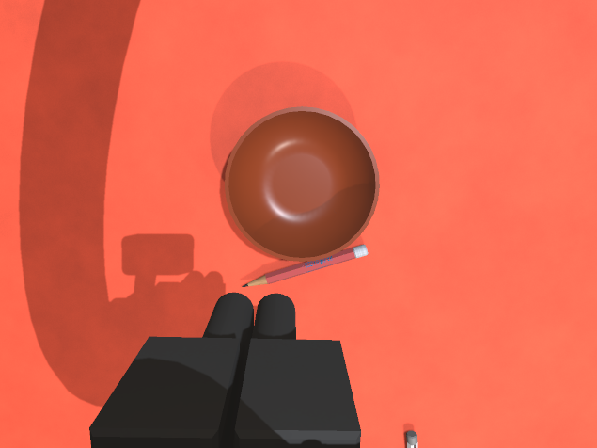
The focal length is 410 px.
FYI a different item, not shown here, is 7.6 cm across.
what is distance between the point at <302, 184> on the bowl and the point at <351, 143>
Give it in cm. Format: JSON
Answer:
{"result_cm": 5.1}
